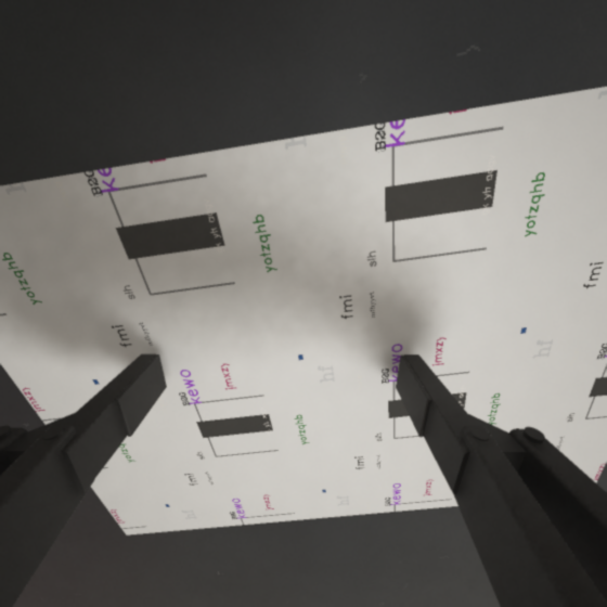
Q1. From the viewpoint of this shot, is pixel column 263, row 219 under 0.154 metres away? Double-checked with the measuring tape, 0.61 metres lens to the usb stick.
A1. yes

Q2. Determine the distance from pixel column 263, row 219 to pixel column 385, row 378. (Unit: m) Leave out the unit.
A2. 0.09

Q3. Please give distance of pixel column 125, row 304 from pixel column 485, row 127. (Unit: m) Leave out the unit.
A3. 0.145

